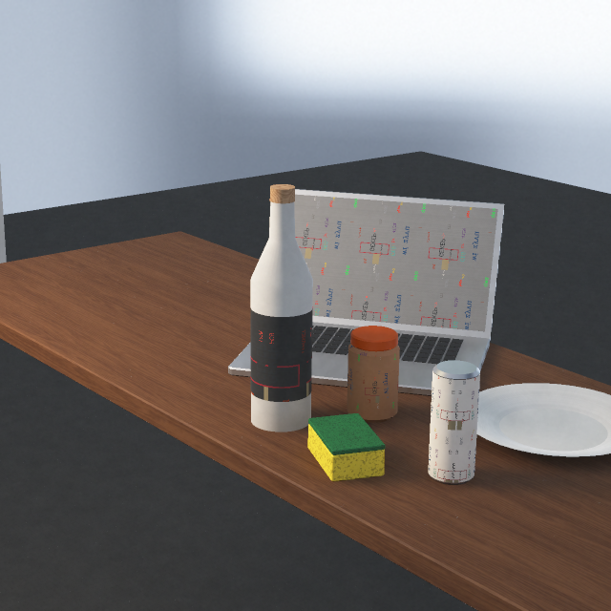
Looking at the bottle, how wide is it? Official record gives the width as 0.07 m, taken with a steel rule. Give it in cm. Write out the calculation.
Actual span: about 7.0 cm (your figure)
Answer: 7.0 cm
